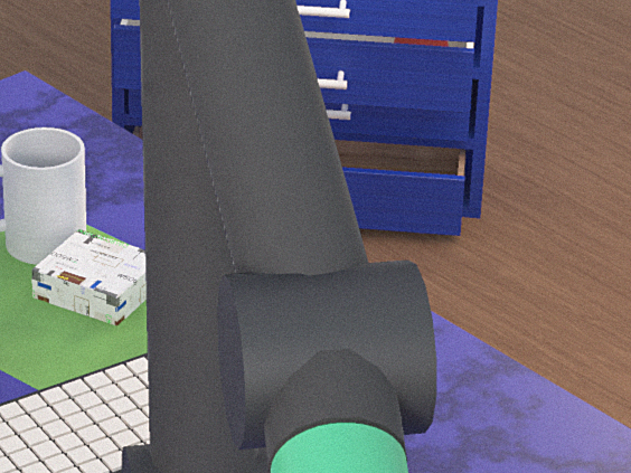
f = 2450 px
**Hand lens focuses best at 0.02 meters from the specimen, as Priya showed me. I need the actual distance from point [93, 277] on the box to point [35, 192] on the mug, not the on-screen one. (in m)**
Around 0.09 meters

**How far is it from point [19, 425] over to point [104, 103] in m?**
Around 1.92 meters

